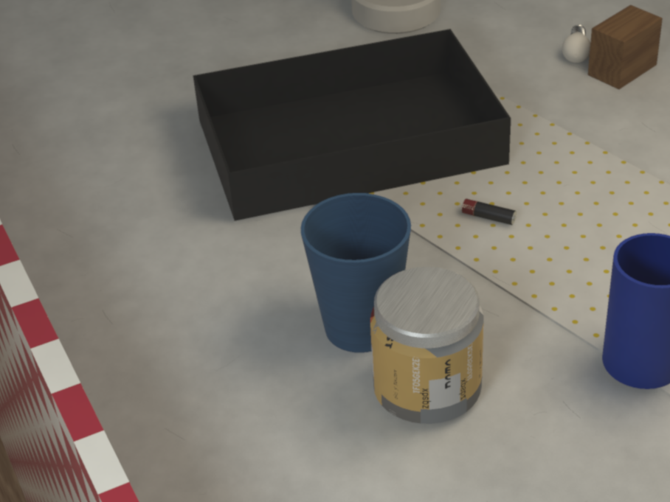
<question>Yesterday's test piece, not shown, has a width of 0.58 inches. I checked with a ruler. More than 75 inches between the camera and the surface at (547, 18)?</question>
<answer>No</answer>
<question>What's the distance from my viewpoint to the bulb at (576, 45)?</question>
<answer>56 inches</answer>
